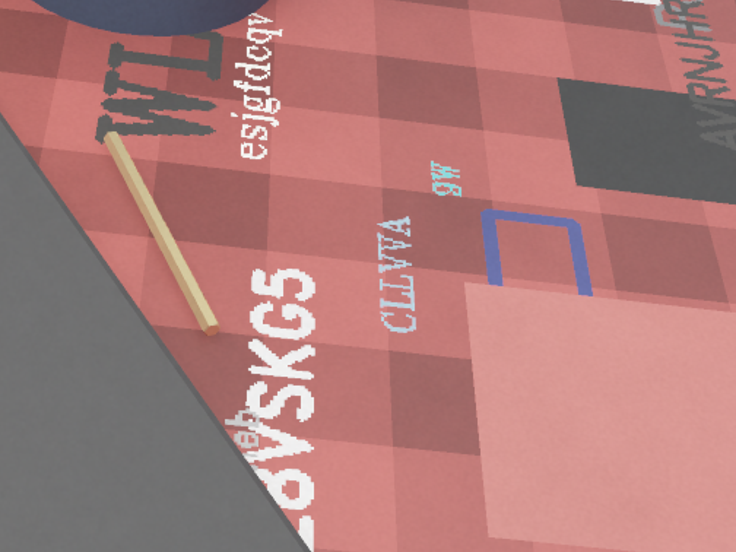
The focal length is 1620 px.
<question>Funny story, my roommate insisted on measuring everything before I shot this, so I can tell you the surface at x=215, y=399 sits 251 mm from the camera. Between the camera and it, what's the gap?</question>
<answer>251 mm.</answer>
